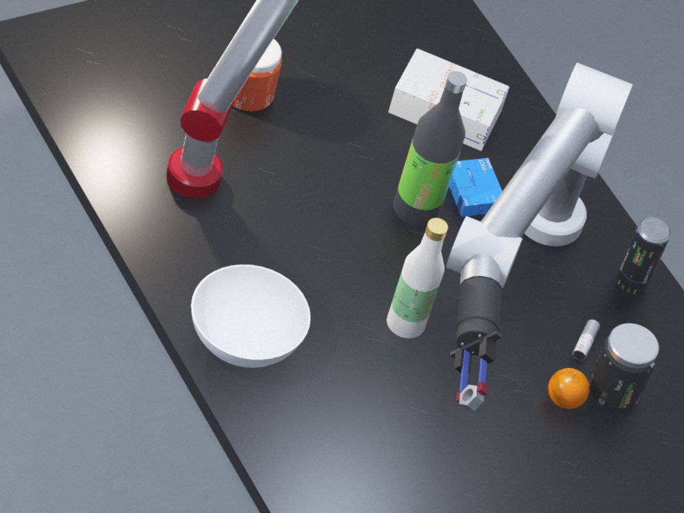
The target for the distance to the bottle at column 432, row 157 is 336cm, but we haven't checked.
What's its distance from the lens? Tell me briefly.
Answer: Around 390cm.
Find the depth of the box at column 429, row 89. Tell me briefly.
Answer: Around 413cm.
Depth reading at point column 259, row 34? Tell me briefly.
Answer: 370cm, roughly.
